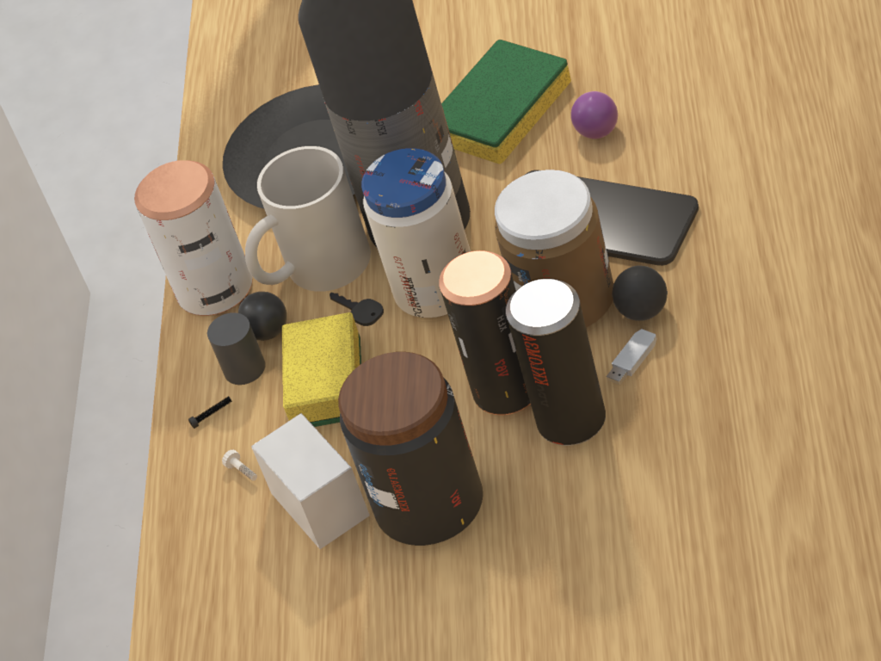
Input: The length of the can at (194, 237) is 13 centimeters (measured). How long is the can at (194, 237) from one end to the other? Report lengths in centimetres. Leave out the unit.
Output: 13
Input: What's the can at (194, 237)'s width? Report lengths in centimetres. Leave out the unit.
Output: 6
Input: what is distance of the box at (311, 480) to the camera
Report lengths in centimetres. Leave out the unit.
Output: 155
